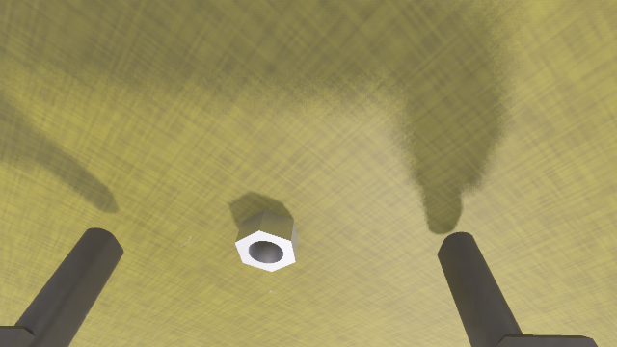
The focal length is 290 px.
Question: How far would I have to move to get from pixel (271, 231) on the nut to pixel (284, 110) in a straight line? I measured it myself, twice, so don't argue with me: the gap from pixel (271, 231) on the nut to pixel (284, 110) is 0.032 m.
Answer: 0.032 m

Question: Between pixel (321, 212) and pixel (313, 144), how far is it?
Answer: 0.022 m

